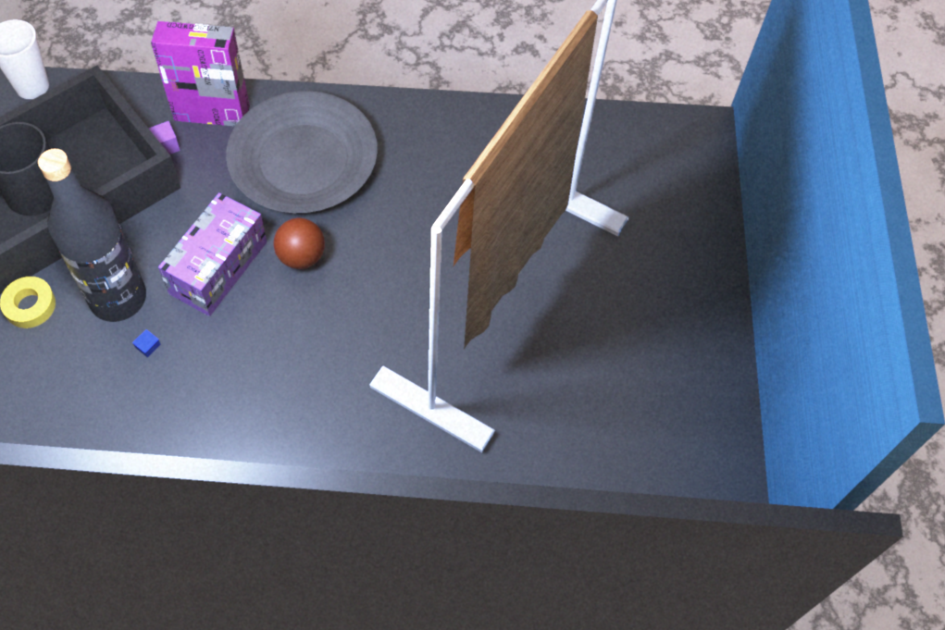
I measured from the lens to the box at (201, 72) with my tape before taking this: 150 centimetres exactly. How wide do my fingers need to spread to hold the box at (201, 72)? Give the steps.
Distance ≈ 150.0 cm (as stated)
Opposite edges: (162, 80), (241, 64)
Size in the image = √((241 − 162)² + (80 − 64)²) = 81 px
Focal length ≈ 1100 px
True size = distance × size in the image / focal length = 150.0 × 81 / 1100 = 11.0 cm
